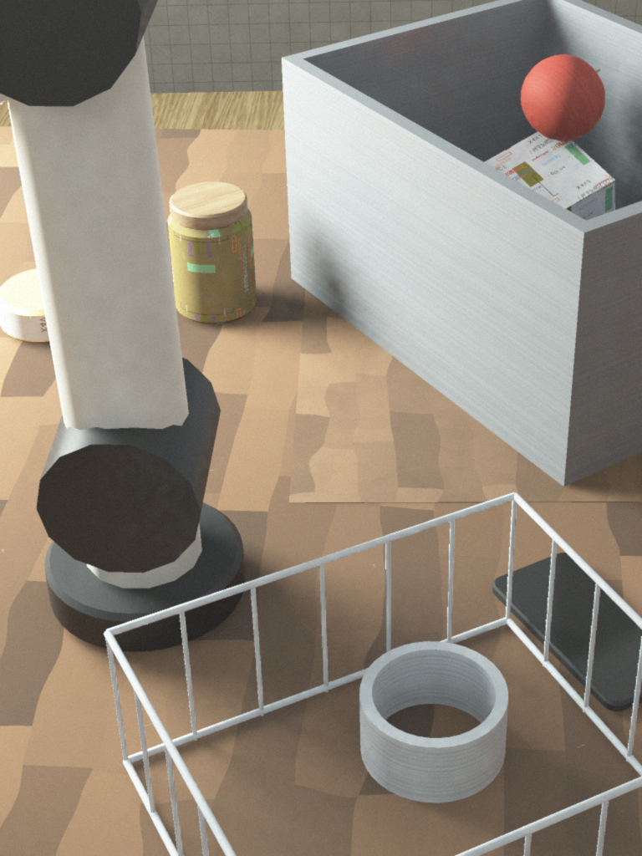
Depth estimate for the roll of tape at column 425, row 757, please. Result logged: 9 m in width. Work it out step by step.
9 m can't be right, so I'll go by the picture.
Actual size ≈ 8.8 cm
Edges: (360, 721), (506, 721)
Size in the image = 506 − 360 = 146 px
Focal length ≈ 1530 px
Depth = focal length × actual size / size in the image = 1530 × 8.8 / 146 = 92.2 cm
